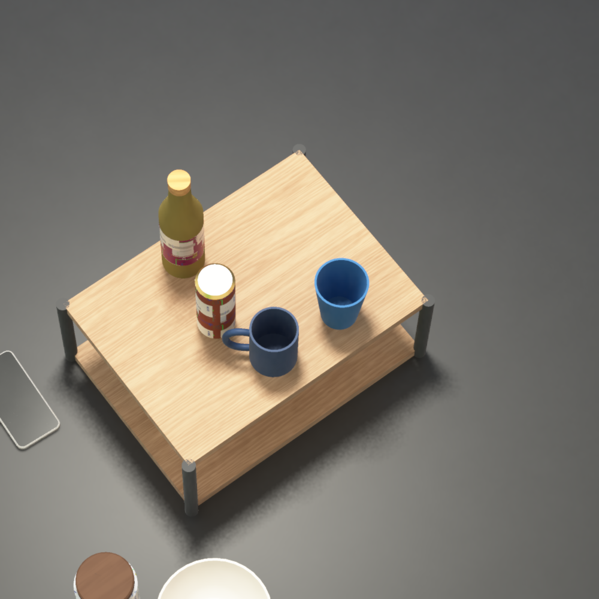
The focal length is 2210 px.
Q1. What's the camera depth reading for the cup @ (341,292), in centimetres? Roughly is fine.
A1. roughly 303 centimetres

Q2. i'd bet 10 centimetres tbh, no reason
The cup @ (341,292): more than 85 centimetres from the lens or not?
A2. yes

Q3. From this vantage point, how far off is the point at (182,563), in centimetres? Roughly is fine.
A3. roughly 306 centimetres

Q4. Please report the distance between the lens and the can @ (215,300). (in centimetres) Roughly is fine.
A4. roughly 290 centimetres

